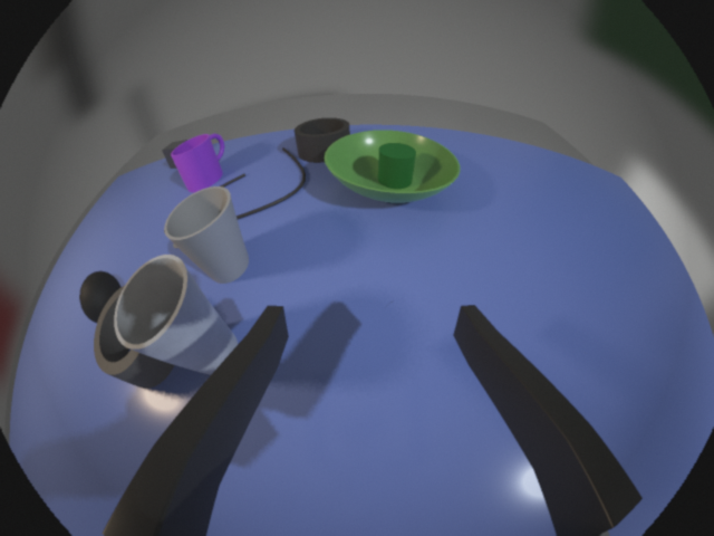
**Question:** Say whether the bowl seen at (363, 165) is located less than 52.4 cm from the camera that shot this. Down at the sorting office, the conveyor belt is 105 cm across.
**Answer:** yes

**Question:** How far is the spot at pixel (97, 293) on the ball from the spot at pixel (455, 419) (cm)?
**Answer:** around 38.1 cm

